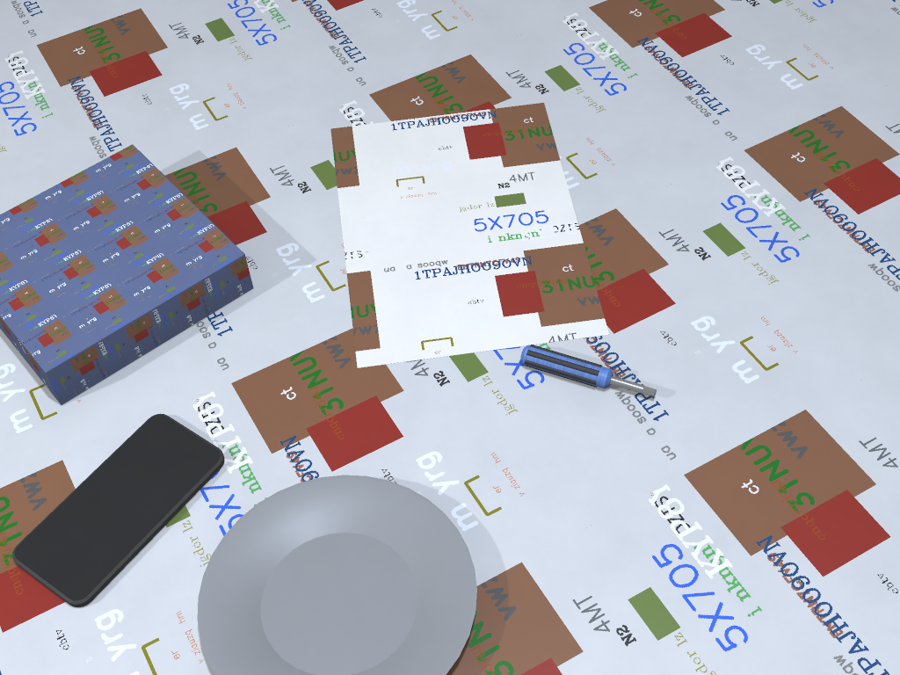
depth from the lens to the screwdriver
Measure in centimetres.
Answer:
Maybe 98.1cm.
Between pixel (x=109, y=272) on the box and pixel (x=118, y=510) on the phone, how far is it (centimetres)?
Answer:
roughly 21.4cm
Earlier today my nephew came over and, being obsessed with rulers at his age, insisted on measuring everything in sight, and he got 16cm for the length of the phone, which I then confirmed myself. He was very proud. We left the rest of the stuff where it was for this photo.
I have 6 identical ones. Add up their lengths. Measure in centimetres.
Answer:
Going by the figure you gave, it's 96cm.
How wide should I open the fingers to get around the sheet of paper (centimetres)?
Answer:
21.1cm wide.
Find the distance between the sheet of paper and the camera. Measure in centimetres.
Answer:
The depth is 110.9cm.
